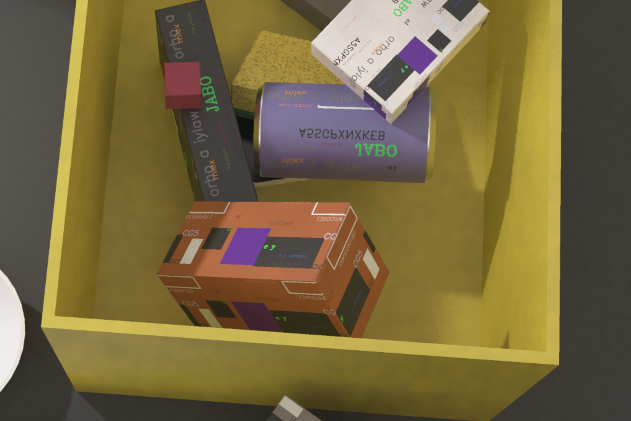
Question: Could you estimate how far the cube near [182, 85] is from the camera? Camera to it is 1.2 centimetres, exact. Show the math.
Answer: 1.2 centimetres can't be right, so I'll go by the picture.
Physical size: about 2.4 cm
Edge pixels: (164, 85), (200, 85)
Apparent size = 200 - 164 = 36 px
Focal length: about 1420 px
Depth = focal length * physical size / apparent size = 1420 * 2.4 / 36 = 94.7 cm
